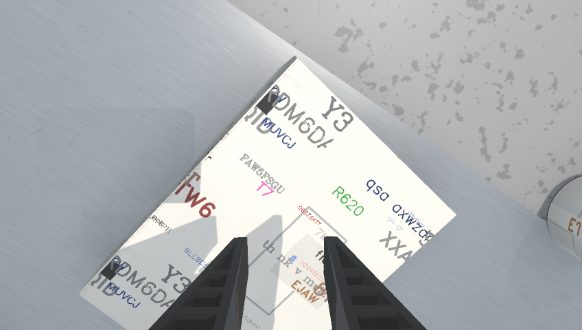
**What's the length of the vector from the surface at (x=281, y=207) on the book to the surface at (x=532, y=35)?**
17.7 cm

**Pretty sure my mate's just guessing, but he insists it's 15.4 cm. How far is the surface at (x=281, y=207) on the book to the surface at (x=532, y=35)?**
17.7 cm

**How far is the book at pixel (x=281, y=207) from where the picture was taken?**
24.9 cm

